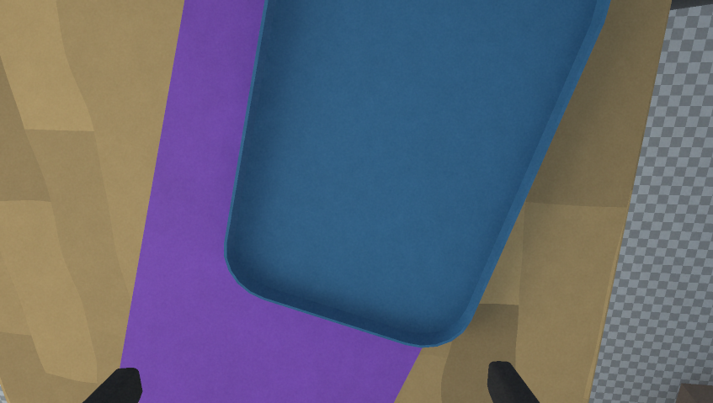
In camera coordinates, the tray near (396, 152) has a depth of 312 millimetres.
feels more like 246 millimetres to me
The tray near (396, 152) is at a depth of 312 millimetres.
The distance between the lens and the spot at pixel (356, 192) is 327 millimetres.
